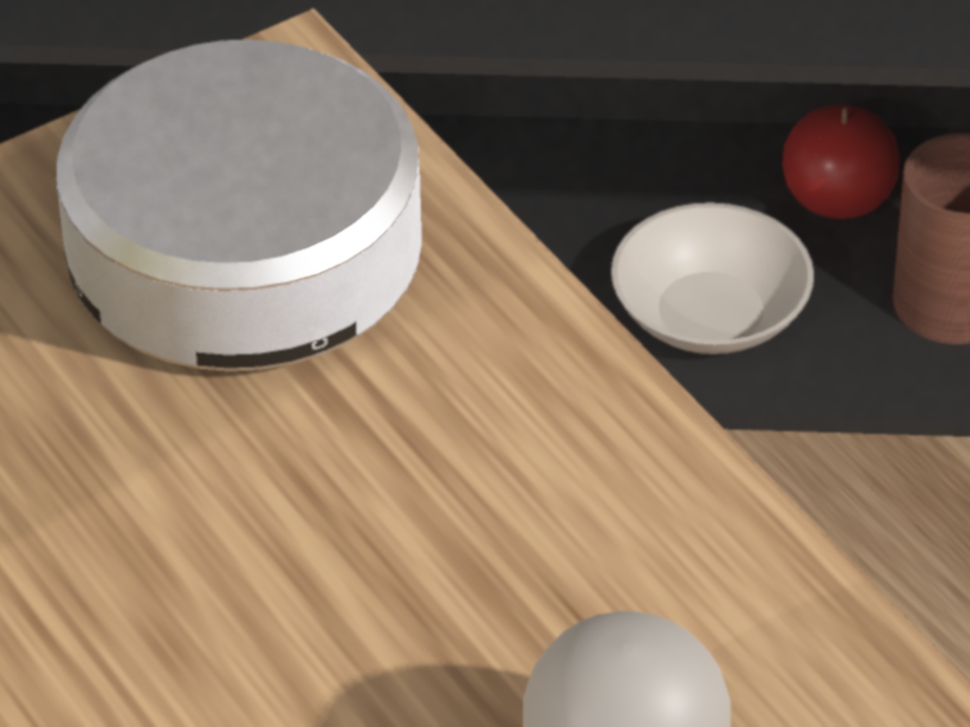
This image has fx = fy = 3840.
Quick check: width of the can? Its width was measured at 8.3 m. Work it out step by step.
8.3 m can't be right, so I'll go by the picture.
Distance from the camera ~ 88.9 cm
Opposite edges: (60, 210), (420, 200)
Apparent span = sqrt((420 - 60)**2 + (210 - 200)**2) = 360 px
True span = distance from the camera * apparent span / focal length = 88.9 * 360 / 3840 = 8.3 cm
